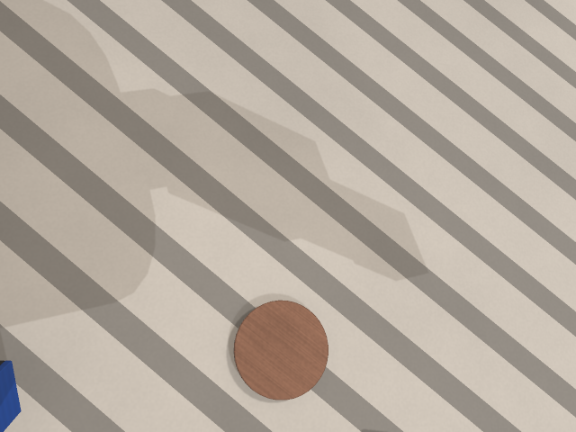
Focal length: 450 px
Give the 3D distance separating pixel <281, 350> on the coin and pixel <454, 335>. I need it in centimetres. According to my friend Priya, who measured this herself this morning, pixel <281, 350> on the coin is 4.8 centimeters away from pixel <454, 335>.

4.8 cm

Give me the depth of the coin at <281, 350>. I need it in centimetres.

11 cm

